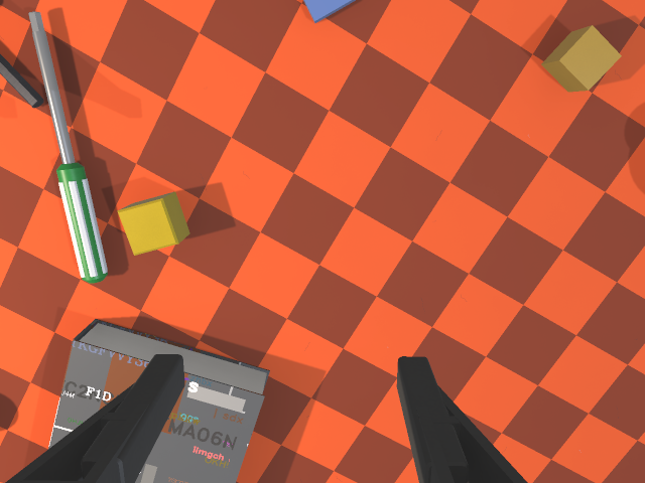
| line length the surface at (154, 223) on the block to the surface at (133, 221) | 1.2 cm. |
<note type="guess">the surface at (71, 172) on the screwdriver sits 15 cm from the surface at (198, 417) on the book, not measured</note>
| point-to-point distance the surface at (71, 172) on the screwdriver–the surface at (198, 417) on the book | 16.3 cm. |
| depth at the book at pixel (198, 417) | 31 cm. |
